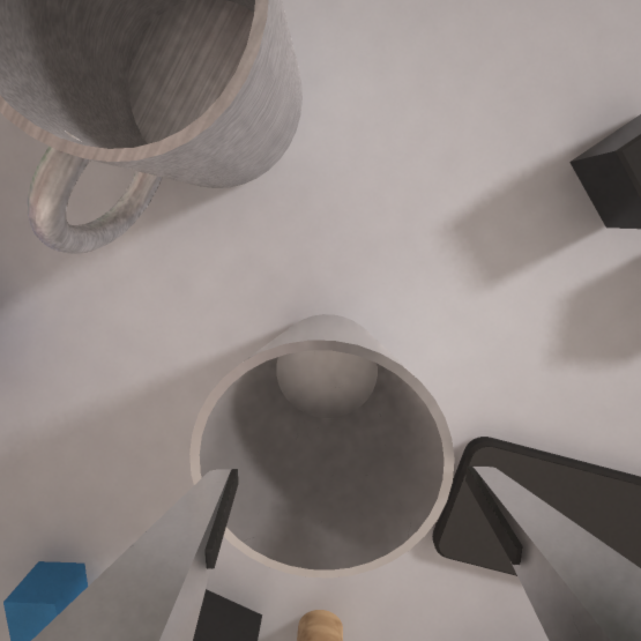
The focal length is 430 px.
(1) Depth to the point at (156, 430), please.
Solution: 227mm
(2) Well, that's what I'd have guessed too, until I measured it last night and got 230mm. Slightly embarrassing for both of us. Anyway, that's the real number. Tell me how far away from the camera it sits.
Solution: 230mm
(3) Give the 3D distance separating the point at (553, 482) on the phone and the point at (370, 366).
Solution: 111mm
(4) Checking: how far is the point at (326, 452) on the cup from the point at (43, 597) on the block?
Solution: 175mm
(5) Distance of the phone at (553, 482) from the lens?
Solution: 219mm
